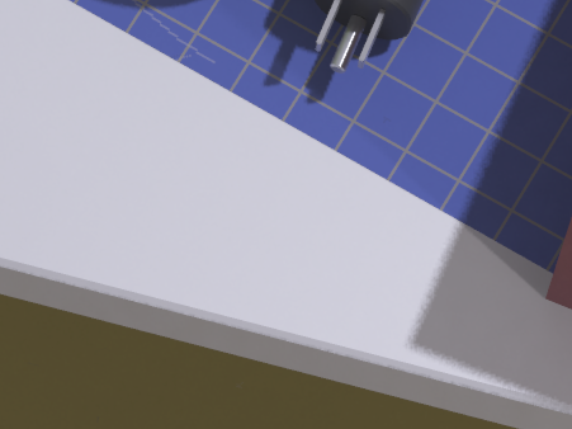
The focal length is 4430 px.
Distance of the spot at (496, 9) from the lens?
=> 1.26 m
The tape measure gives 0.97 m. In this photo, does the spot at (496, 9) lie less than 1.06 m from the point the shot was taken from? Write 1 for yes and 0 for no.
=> 1
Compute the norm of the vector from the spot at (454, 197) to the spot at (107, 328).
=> 0.51 m
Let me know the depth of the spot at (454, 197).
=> 0.96 m
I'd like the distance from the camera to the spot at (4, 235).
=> 0.95 m
